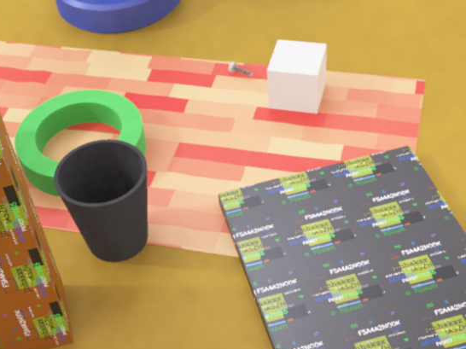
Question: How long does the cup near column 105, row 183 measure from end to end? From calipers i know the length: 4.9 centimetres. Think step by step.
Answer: Physical span = 4.9 cm (from the question)
No estimate is needed, so the answer is 4.9 cm.
